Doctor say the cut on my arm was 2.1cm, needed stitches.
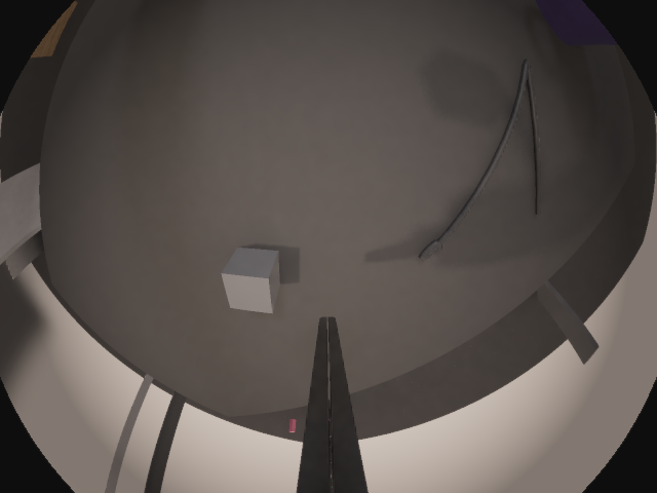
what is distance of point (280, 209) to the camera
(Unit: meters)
About 0.145 m

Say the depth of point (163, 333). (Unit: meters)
About 0.234 m

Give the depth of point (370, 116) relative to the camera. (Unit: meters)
About 0.114 m

